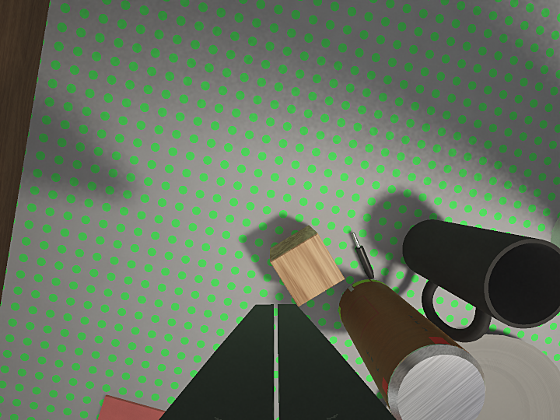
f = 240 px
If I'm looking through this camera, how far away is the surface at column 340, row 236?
It's 269 mm away.
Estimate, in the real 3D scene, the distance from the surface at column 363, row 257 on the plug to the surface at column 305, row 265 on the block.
I get 81 mm.
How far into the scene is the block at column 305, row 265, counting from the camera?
Approximately 218 mm.
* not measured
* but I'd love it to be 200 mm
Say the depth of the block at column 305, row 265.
I'd estimate 218 mm.
